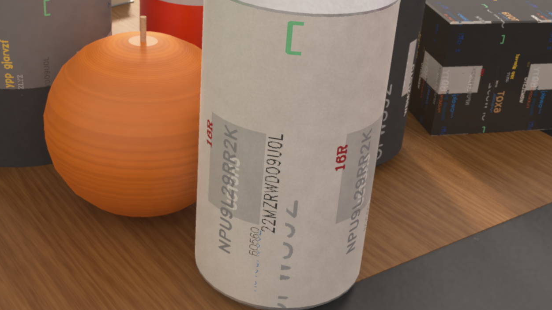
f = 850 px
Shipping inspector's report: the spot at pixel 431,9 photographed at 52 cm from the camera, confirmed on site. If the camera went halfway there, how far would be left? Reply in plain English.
It works out to 26 cm.
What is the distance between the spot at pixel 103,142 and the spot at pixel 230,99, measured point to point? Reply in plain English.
7.9 cm
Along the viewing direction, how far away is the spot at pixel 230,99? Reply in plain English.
The depth is 32.7 cm.
